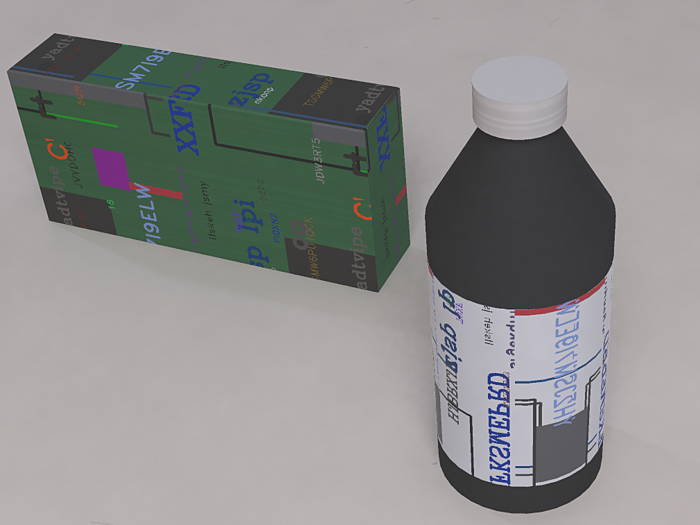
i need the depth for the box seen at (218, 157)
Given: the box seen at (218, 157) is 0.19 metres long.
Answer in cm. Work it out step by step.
Actual size: about 19.0 cm (as stated)
Edges: (24, 132), (406, 192)
Size in the image = sqrt((406 - 24)^2 + (192 - 132)^2) = 387 px
Focal length: about 1280 px
Distance = focal length * actual size / size in the image = 1280 * 19.0 / 387 = 62.8 cm
